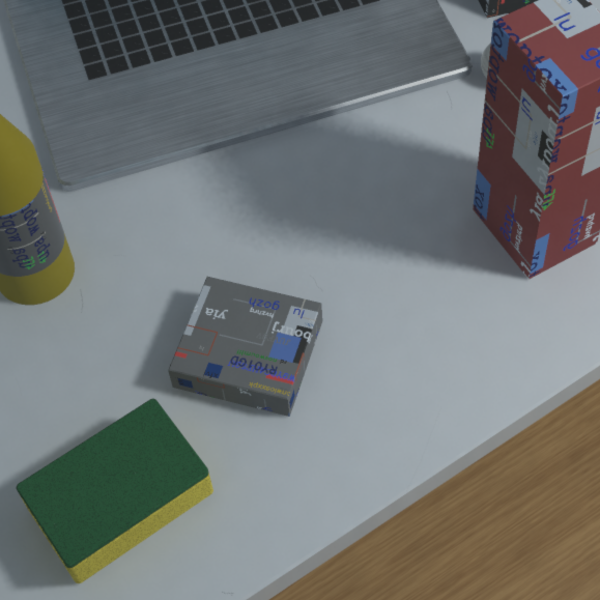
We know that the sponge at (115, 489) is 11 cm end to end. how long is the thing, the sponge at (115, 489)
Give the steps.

Real size ≈ 11.0 cm (your figure)
So the length is 11.0 cm.
